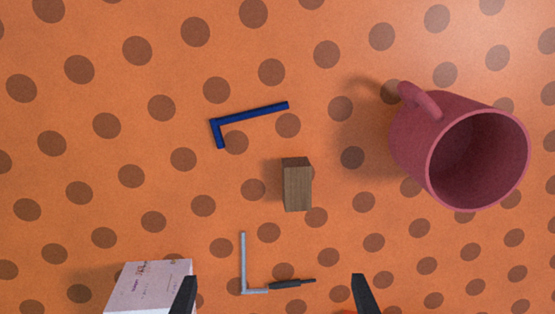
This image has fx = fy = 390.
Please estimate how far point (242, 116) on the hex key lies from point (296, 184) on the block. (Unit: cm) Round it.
8 cm.
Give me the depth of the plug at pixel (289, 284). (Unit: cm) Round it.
43 cm.
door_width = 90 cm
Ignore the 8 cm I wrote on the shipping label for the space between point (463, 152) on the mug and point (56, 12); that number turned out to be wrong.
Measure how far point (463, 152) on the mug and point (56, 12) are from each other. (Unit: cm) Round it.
41 cm.
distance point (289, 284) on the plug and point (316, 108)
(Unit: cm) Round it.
20 cm.
